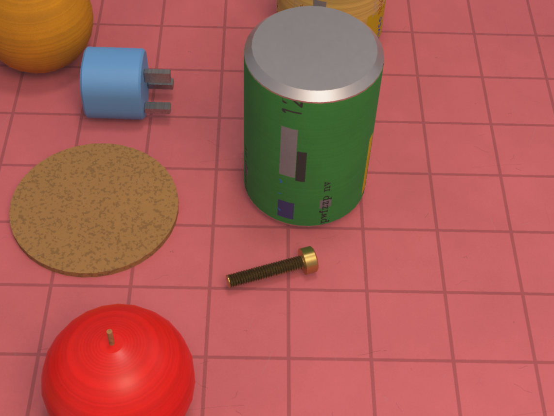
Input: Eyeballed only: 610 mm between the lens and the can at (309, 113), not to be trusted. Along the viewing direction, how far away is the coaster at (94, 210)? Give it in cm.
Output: About 57.1 cm.
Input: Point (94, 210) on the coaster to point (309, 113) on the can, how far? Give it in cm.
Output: I get 15.4 cm.
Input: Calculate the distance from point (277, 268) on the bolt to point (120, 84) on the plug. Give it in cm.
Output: Straight line: 15.3 cm.
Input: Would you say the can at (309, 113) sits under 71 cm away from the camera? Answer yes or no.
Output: yes
